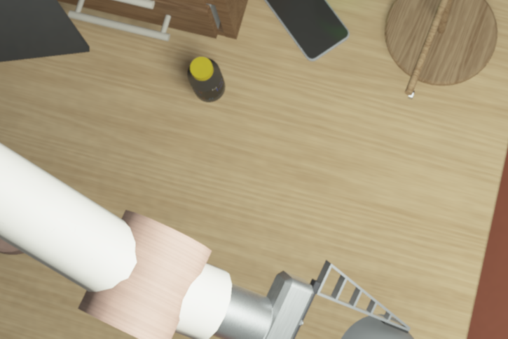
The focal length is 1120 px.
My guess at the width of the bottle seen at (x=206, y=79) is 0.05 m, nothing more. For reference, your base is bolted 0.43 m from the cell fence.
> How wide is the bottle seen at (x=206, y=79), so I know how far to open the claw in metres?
0.04 m.
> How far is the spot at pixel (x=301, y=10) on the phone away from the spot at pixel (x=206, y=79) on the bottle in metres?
0.19 m.
